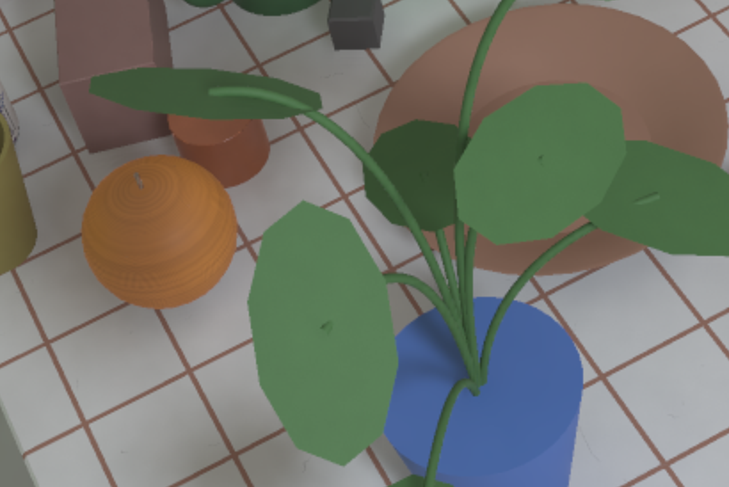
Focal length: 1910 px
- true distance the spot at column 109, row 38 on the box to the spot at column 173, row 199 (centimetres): 13.8
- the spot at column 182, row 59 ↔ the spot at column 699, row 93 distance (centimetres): 30.4
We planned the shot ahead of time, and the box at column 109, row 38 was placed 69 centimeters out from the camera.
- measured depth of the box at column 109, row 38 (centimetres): 69
